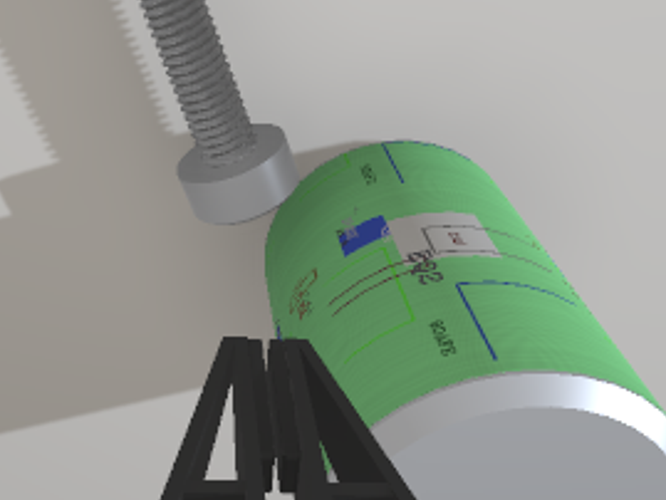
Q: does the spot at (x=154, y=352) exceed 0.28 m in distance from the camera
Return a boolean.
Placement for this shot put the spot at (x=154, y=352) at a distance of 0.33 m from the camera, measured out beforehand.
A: true
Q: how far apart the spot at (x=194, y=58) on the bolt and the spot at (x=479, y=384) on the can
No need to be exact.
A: about 0.12 m
